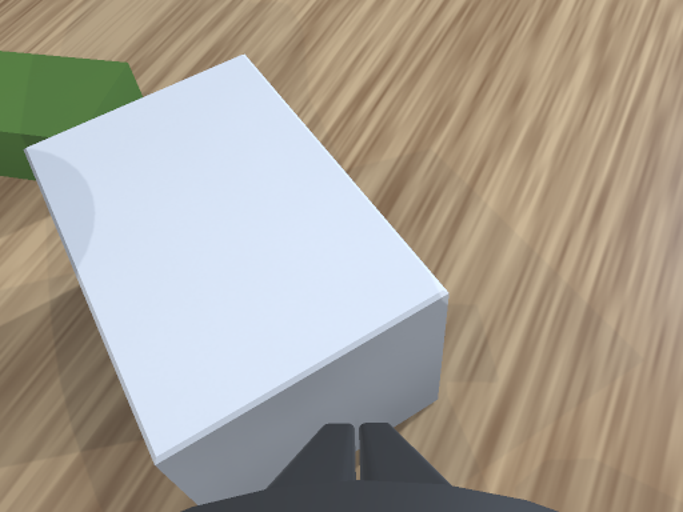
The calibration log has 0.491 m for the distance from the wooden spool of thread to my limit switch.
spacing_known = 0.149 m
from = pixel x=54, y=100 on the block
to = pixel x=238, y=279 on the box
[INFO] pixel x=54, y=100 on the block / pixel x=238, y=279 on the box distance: 0.149 m.
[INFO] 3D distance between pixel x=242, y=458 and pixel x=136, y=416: 0.027 m.
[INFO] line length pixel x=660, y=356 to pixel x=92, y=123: 0.185 m.
